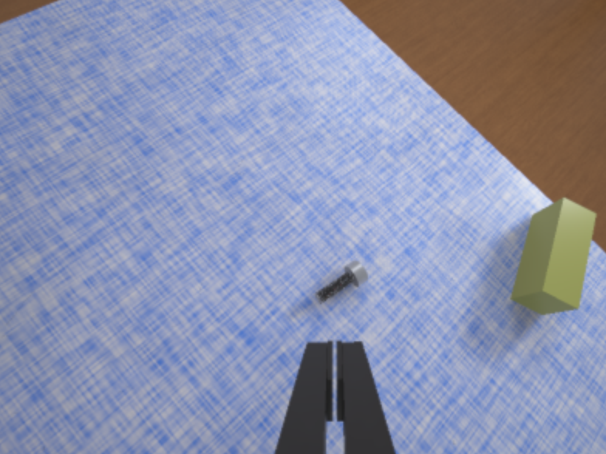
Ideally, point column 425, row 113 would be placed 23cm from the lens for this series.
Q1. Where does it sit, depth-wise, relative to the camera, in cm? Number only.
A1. 28.9

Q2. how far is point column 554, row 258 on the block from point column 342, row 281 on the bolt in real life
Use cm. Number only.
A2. 13.3

